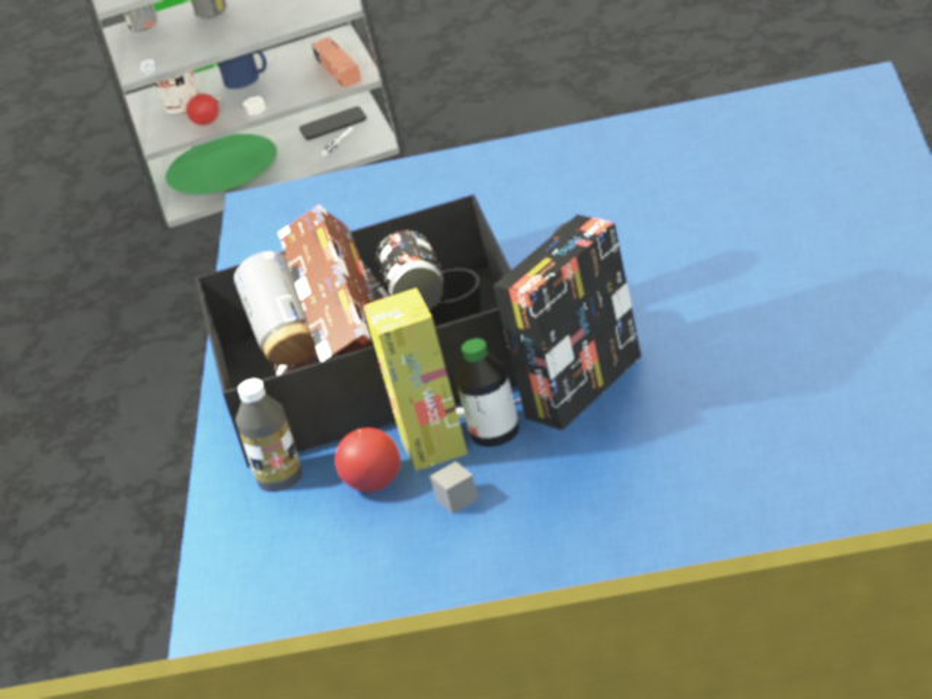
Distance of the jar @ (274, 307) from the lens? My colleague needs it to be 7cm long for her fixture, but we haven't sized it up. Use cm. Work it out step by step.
Physical size ≈ 14.9 cm
Endpoints: (255, 254), (291, 362)
Size in pixels = √((291 - 255)² + (362 - 254)²) = 114 px
Focal length ≈ 2170 px
Distance = focal length × physical size / size in pixels = 2170 × 14.9 / 114 = 283.6 cm
